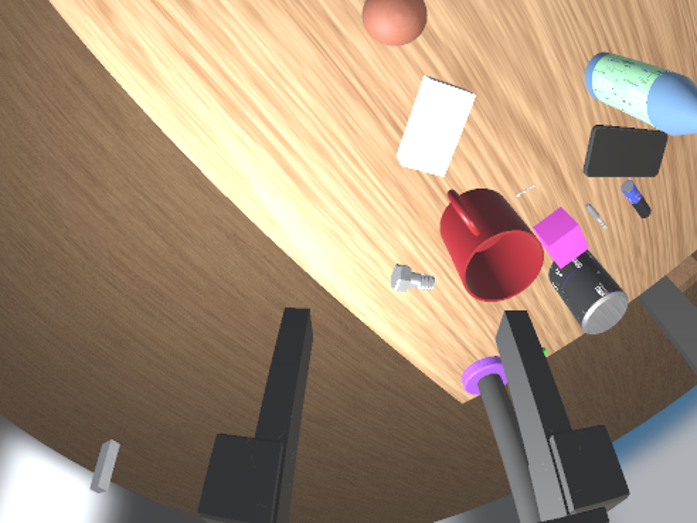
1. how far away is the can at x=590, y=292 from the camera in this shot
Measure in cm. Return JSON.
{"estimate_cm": 40.7}
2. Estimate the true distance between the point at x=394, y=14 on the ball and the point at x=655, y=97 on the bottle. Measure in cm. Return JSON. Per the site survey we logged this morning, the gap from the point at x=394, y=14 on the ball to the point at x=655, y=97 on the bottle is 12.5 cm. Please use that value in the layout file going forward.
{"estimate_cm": 12.5}
